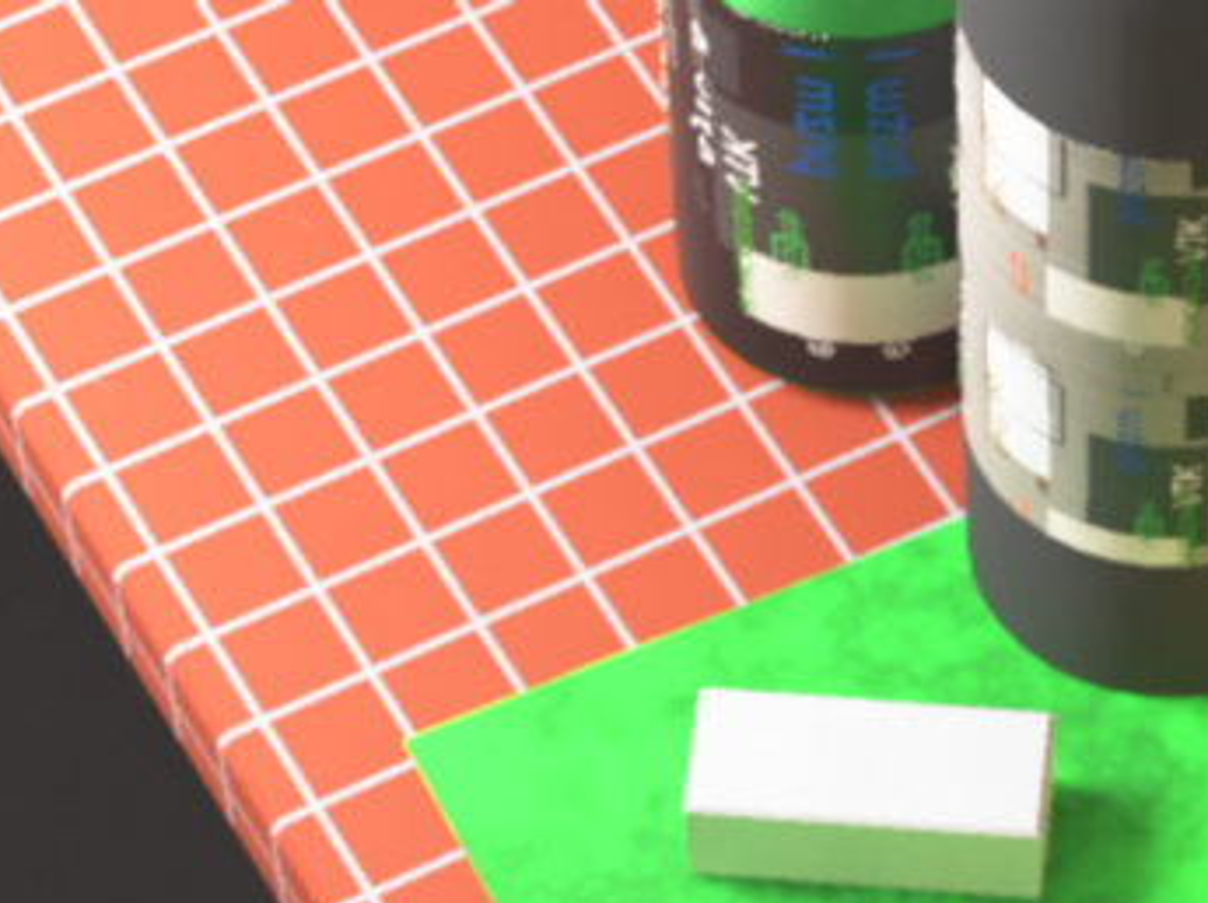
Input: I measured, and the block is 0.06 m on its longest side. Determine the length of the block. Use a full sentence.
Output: The true length of the block, not its pixel size, is 0.06 m.
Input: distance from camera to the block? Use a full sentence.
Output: The camera sees the block at a depth of 1.19 m.
